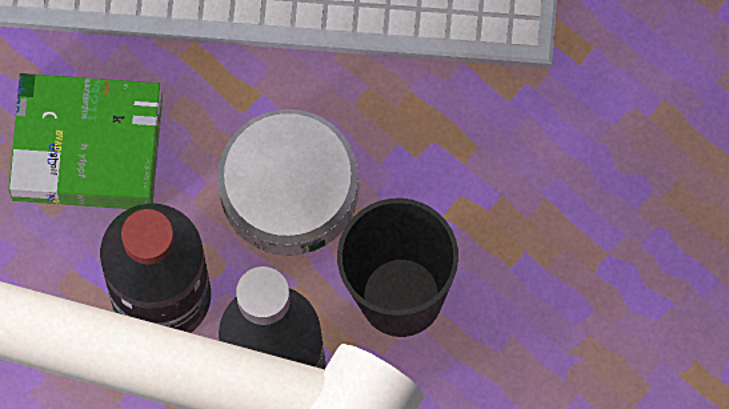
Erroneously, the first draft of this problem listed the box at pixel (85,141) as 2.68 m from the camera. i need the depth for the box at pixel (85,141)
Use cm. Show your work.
Real size ≈ 8.8 cm
Edges: (13, 136), (158, 147)
Size in pixels = √((158 - 13)² + (147 - 136)²) = 145 px
Focal length ≈ 6130 px
Depth = focal length · real size / size in pixels = 6130 · 8.8 / 145 = 372.0 cm
